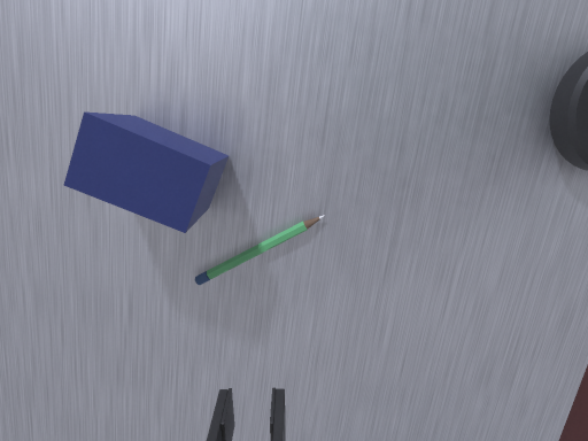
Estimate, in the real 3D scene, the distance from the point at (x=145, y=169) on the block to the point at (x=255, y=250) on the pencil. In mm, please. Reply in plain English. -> 102 millimetres
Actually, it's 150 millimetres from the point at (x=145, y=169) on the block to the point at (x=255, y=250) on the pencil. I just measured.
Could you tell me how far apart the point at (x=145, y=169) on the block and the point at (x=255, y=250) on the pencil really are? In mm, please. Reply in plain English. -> It comes to 150 millimetres.
